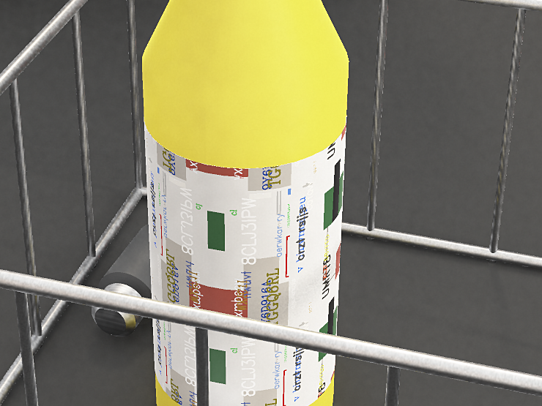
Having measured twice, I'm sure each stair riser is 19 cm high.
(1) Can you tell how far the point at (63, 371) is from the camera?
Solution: 52.2 cm
